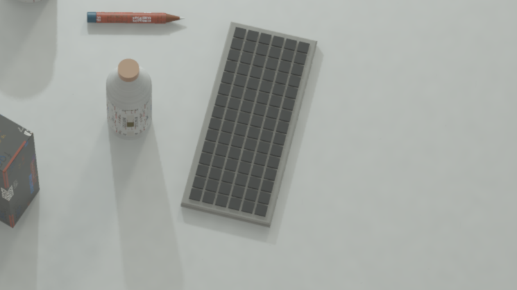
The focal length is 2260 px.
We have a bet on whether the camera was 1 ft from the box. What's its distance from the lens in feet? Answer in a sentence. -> The box sits about 9.9 ft away.
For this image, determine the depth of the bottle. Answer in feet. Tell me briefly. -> Looks like 10.3 ft.
